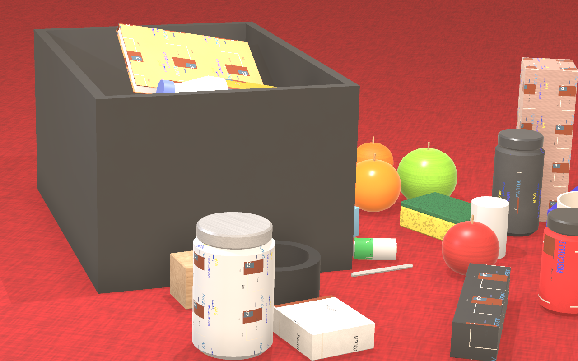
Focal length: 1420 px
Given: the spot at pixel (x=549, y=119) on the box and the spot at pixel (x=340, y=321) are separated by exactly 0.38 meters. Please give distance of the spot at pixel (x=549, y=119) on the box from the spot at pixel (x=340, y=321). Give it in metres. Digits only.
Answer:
0.38
